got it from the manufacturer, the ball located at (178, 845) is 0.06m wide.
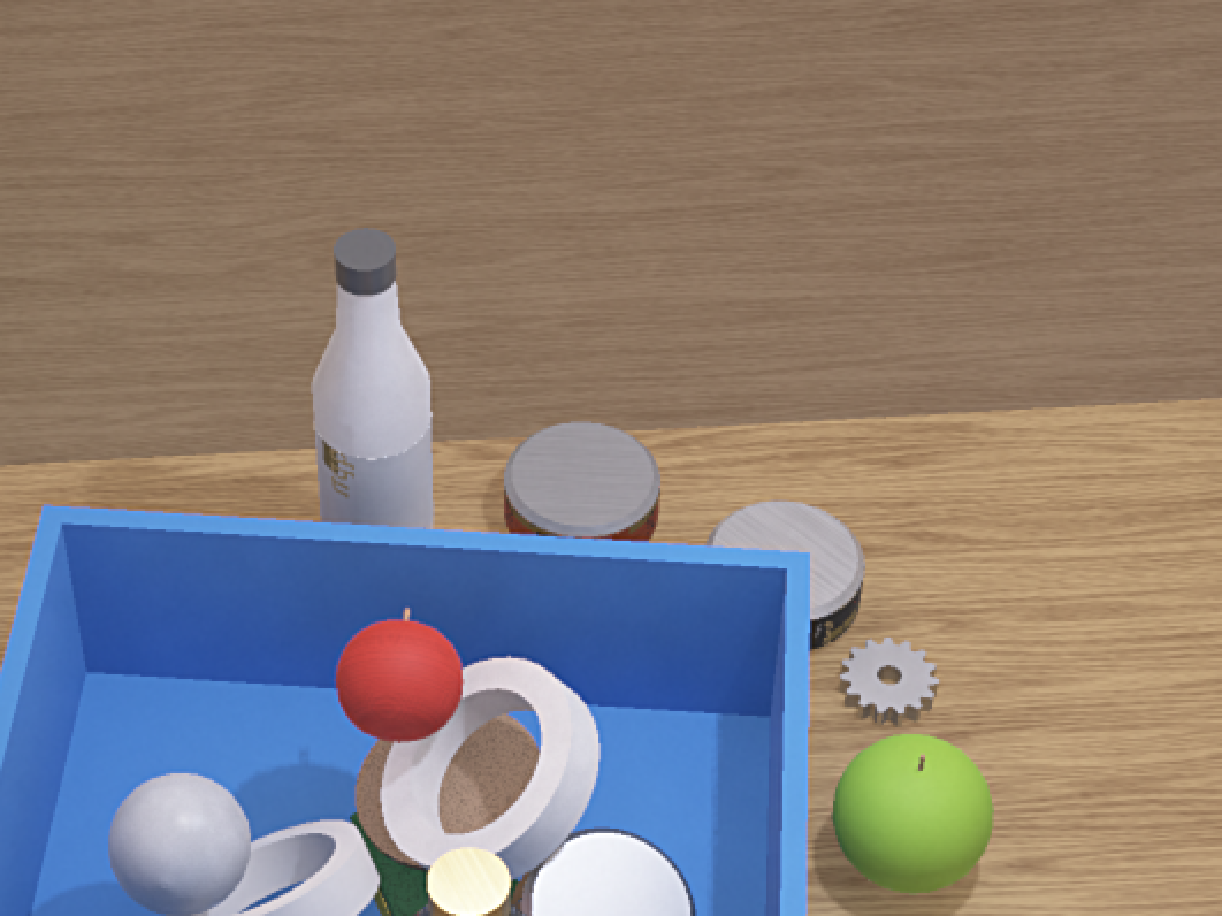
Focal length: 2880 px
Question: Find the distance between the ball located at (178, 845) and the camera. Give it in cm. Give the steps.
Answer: True span = 6.0 cm (from the question)
Opposite edges: (109, 844), (249, 844)
Apparent span = 249 − 109 = 140 px
Depth = focal length × true span ÷ apparent span = 2880 × 6.0 ÷ 140 = 123.4 cm
